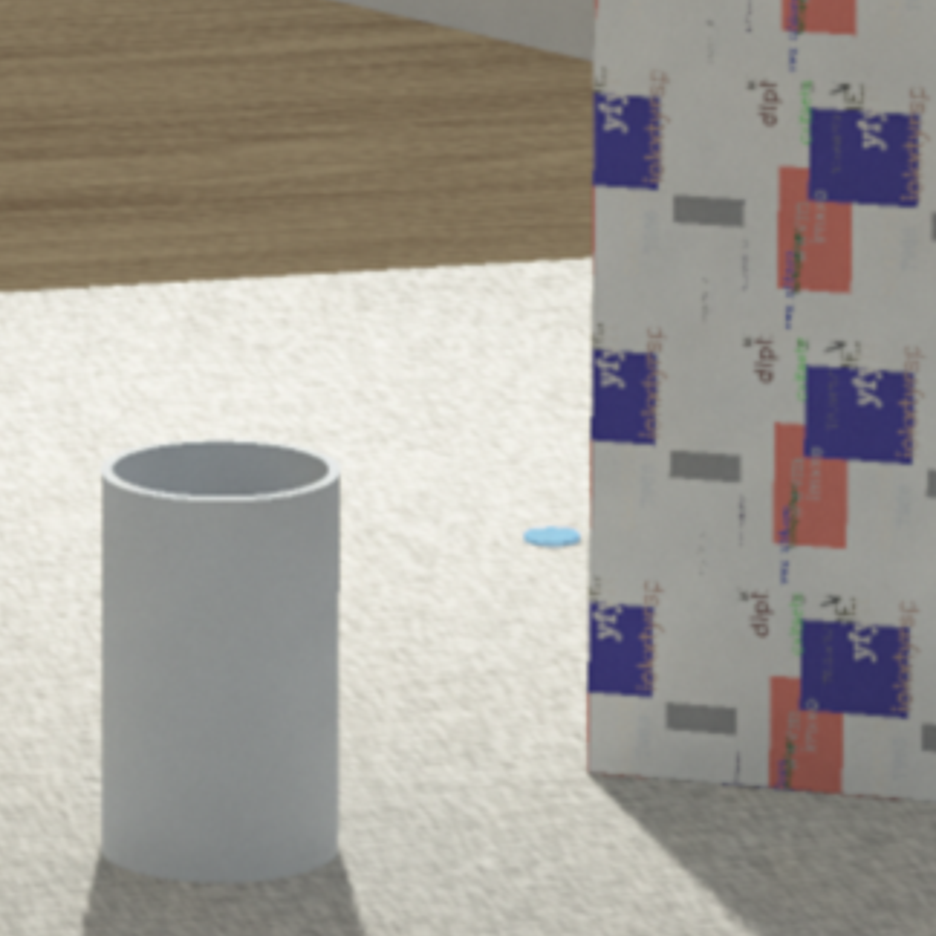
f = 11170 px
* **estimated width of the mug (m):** 0.07
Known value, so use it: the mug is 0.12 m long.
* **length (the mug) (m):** 0.12
